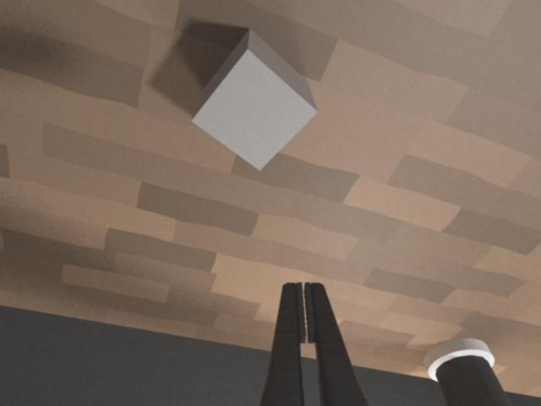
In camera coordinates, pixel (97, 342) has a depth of 59 cm.
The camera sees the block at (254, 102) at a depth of 22 cm.
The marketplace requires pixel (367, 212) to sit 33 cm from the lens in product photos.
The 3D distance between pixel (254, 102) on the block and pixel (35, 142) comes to 20 cm.
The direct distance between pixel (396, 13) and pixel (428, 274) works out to 28 cm.
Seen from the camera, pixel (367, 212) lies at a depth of 35 cm.
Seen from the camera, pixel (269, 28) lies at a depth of 25 cm.
